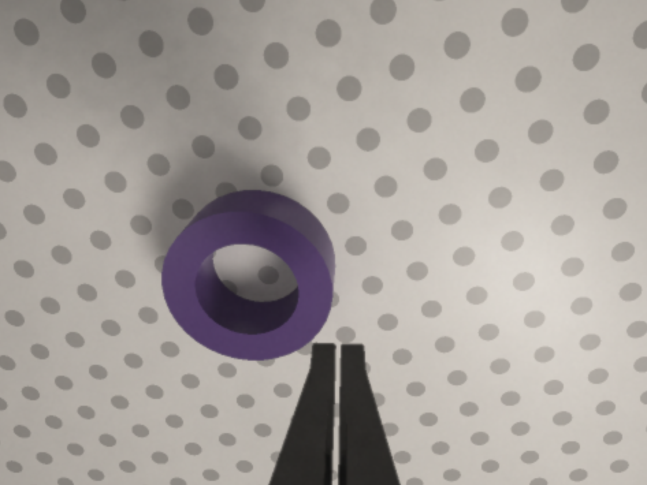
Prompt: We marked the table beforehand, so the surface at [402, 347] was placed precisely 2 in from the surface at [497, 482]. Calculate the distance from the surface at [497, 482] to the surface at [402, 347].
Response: You said it's 2 in.

